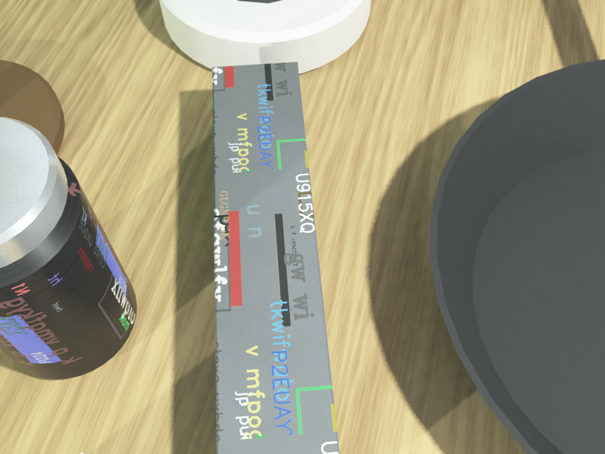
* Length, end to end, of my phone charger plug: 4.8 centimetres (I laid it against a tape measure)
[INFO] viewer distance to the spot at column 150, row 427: 27.7 centimetres
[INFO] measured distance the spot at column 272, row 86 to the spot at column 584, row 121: 16.4 centimetres
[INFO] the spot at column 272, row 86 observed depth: 32.6 centimetres
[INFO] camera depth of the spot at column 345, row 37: 37.9 centimetres
